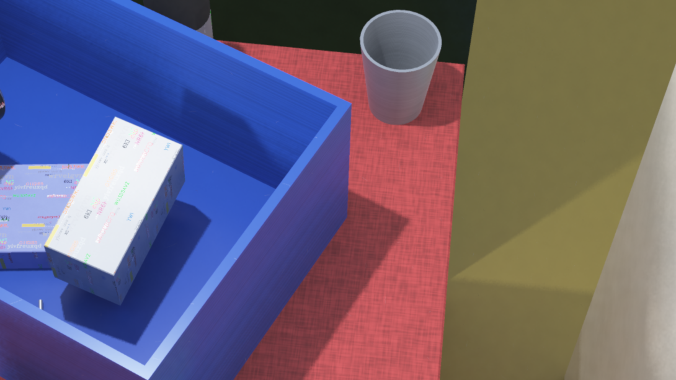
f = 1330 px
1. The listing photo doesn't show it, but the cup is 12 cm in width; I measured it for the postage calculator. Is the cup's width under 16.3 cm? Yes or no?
yes
